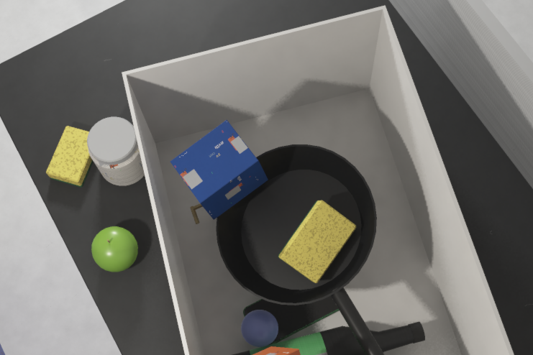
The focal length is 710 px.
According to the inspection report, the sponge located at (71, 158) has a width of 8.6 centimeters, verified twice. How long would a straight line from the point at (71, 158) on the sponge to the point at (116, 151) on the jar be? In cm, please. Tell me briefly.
Straight line: 15.6 centimeters.
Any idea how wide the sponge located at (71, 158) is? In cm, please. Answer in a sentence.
No need to estimate: it's 8.6 centimeters.
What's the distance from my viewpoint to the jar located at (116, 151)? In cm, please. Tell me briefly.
147.2 centimeters from the camera.
